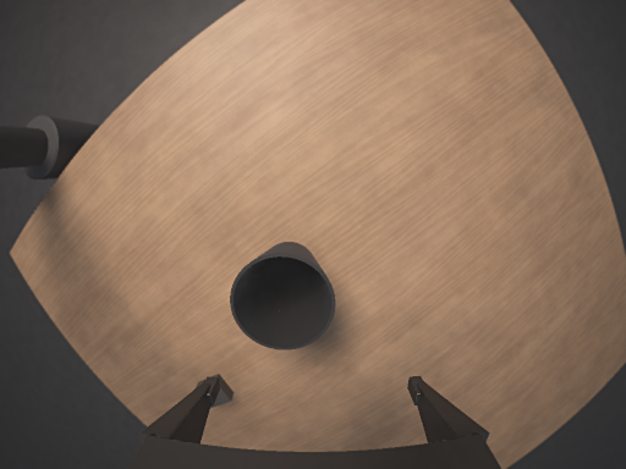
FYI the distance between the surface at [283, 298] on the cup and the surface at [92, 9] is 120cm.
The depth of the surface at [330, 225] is 31cm.
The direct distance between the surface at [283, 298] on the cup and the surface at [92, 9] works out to 120cm.
